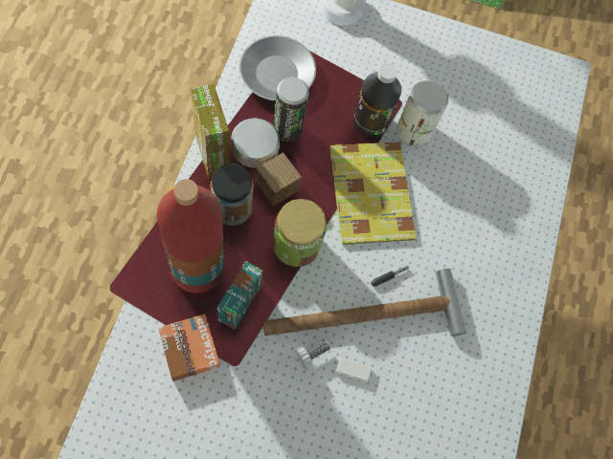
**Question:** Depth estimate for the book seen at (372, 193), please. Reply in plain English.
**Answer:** About 128 centimetres from the camera.

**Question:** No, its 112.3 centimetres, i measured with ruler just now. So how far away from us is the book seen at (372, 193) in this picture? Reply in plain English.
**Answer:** The camera is 112.3 centimetres from the book seen at (372, 193).

